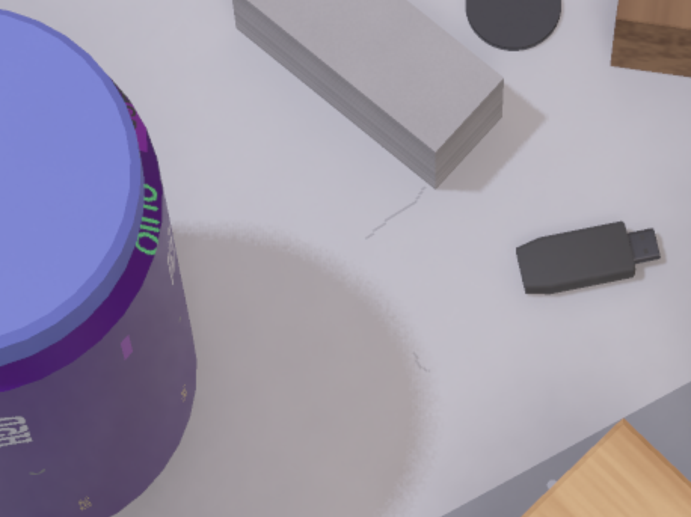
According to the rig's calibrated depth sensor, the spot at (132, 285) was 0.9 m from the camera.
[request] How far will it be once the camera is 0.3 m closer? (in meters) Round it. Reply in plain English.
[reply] Going by the figure you gave, it's 0.6 m.
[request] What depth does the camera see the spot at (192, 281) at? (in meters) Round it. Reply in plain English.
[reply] Depth: 1.05 m.
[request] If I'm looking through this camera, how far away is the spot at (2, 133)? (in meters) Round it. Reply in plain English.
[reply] The depth is 0.89 m.
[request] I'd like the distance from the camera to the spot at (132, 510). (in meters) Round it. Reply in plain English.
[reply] That's 1.03 m.
